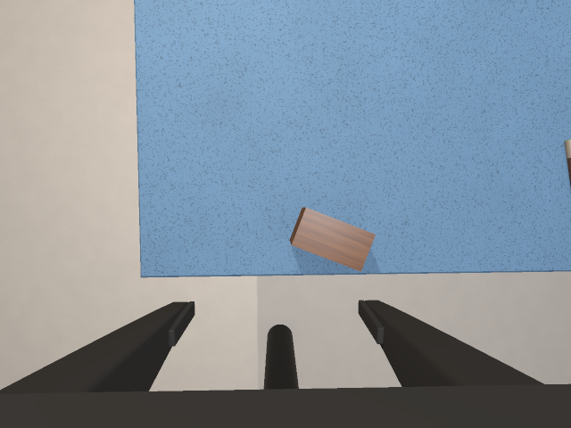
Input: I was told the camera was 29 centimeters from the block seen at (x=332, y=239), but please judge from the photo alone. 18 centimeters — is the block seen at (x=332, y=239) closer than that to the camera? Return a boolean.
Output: false
